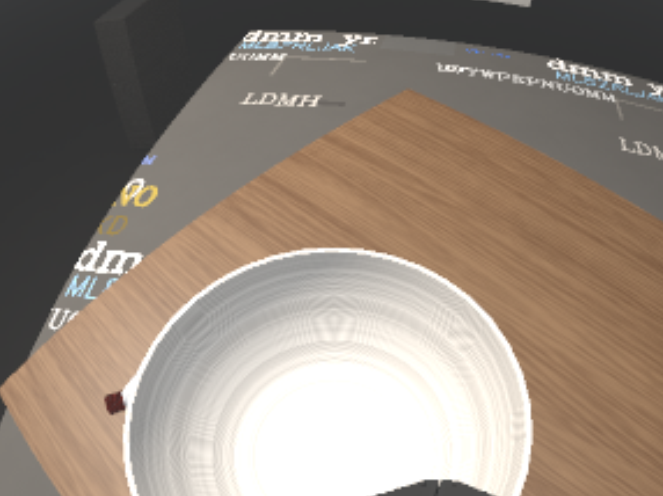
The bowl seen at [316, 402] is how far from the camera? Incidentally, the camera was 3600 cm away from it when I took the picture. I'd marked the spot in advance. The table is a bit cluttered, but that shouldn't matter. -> 3600 cm can't be right. It looks like about 28.3 cm.
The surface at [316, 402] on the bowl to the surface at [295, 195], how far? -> 17.8 cm
